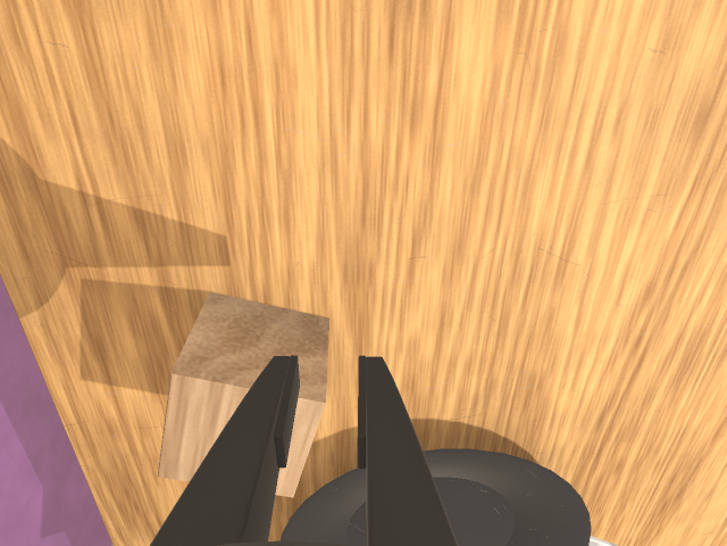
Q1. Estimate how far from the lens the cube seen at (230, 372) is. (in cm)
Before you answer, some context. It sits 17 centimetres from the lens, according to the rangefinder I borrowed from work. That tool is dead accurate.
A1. 17 centimetres

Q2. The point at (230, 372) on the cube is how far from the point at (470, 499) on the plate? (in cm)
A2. 18.5 centimetres

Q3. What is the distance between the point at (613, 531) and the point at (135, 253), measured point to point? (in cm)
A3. 33.8 centimetres

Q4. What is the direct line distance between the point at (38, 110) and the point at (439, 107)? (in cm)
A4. 14.7 centimetres

